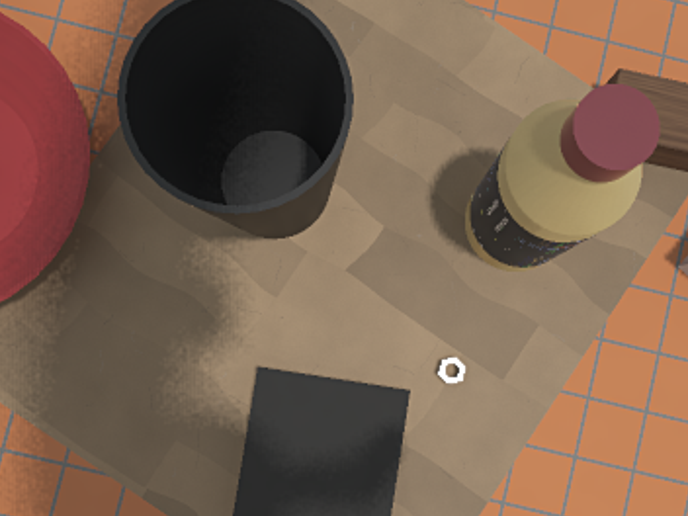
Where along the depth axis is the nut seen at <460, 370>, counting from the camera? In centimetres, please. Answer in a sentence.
The camera sees the nut seen at <460, 370> at a depth of 30.3 cm.
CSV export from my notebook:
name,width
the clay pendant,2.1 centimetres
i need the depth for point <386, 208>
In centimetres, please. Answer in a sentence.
The distance between the lens and point <386, 208> is 32.8 cm.
